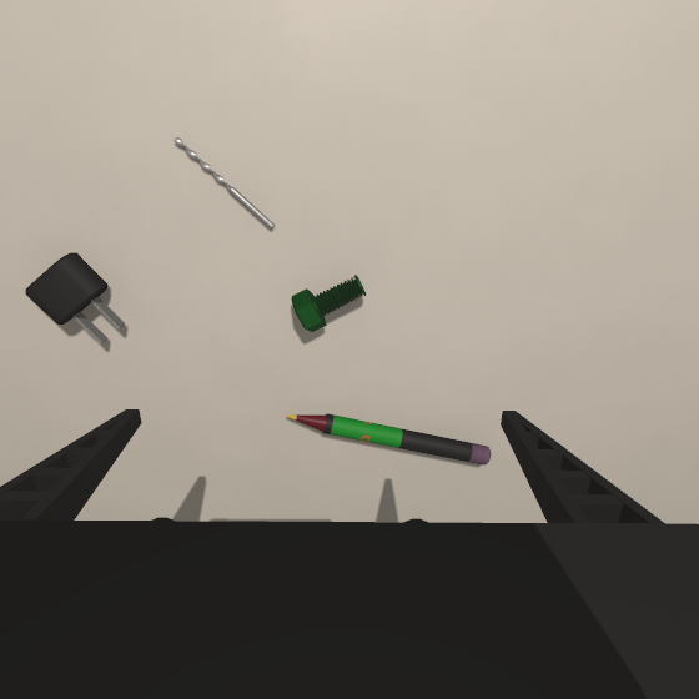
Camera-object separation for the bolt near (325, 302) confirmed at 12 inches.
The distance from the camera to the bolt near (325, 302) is 12 inches.
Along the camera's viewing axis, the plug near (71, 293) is 12 inches out.
